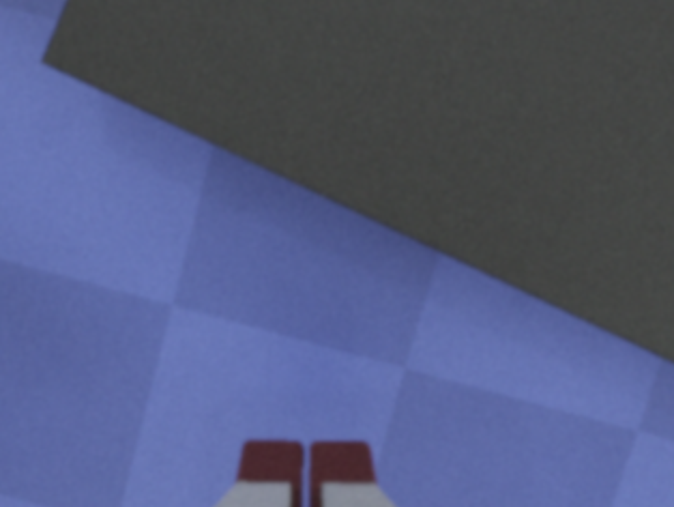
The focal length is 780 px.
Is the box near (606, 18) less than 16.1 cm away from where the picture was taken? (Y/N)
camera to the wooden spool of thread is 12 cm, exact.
Y.

